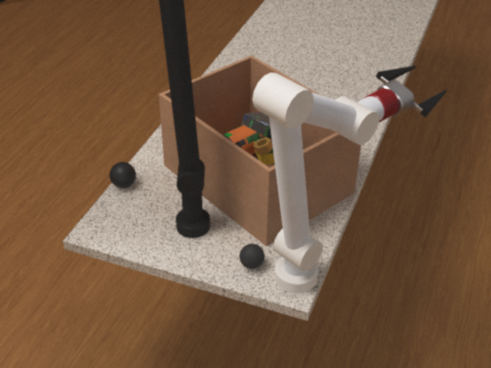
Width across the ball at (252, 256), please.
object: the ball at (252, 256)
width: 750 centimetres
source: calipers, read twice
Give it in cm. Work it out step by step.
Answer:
750 centimetres can't be right, so I'll go by the picture.
Distance from the camera: about 161.0 cm
Edge pixels: (239, 256), (264, 256)
Size in the image = 264 - 239 = 25 px
Focal length: about 730 px
Physical size = distance from the camera * size in the image / focal length = 161.0 * 25 / 730 = 5.5 cm
